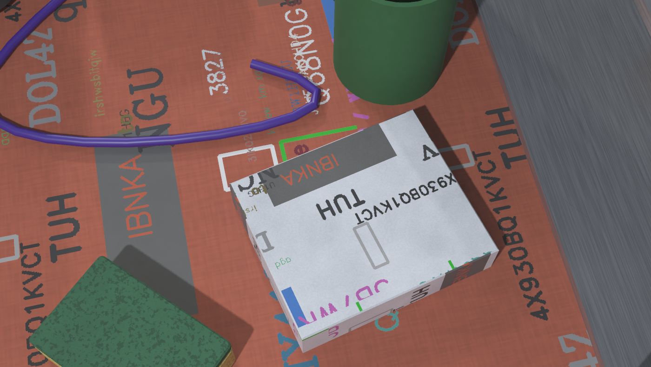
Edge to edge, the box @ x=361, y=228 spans 5 inches.
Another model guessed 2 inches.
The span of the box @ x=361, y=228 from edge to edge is 5 inches.
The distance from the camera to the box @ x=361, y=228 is 17 inches.
